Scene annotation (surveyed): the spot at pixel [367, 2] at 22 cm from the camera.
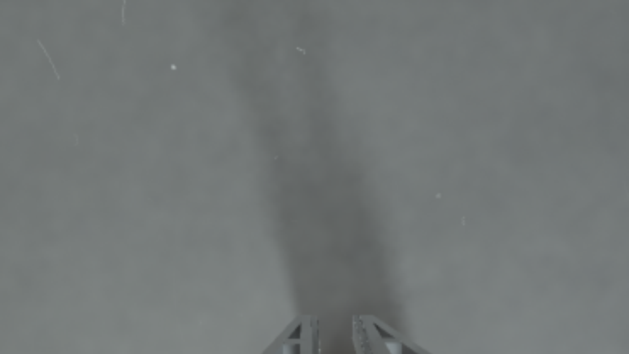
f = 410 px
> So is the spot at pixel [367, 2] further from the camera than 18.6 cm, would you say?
yes
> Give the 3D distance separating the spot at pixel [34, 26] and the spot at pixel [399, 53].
about 19.8 cm
